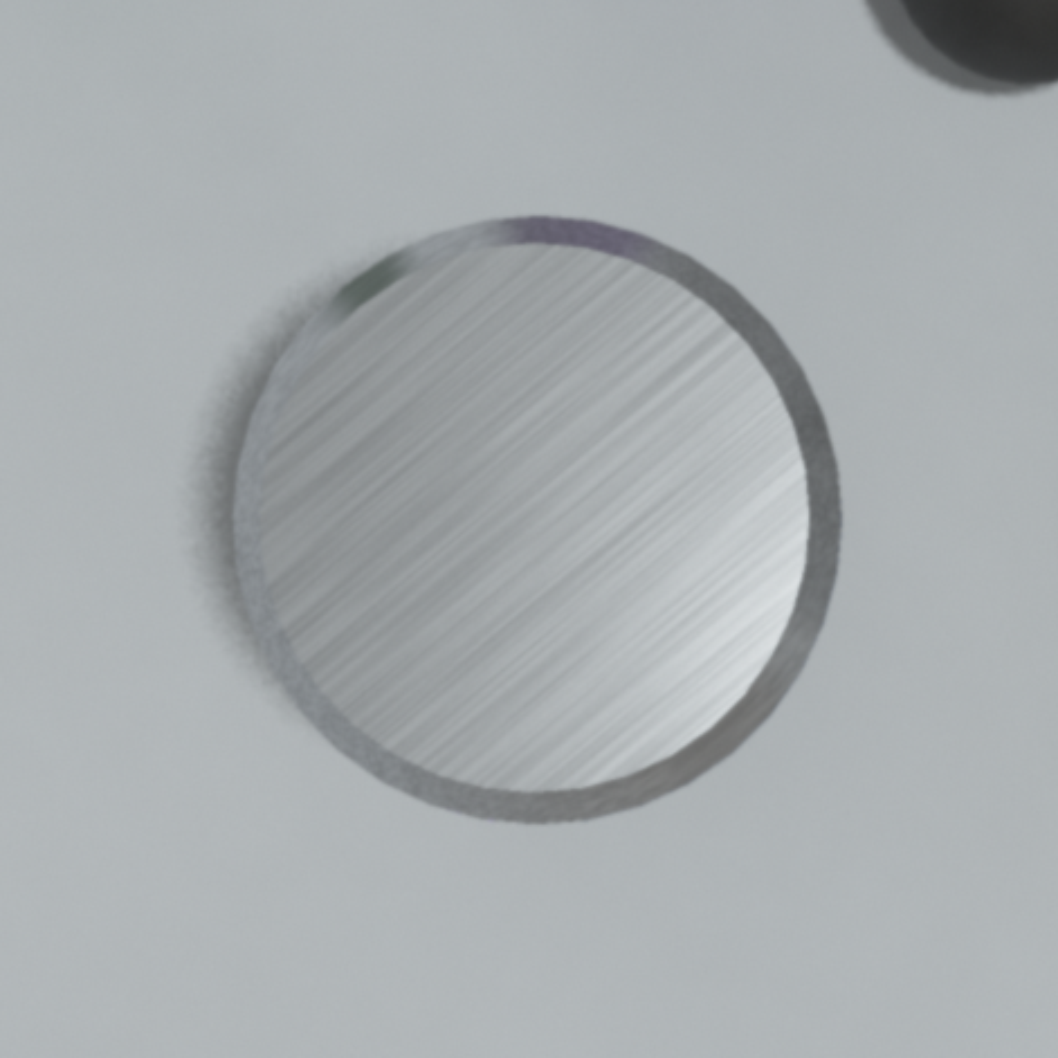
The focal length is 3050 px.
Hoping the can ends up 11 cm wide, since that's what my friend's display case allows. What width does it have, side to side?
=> 7 cm
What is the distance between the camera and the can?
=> 37 cm
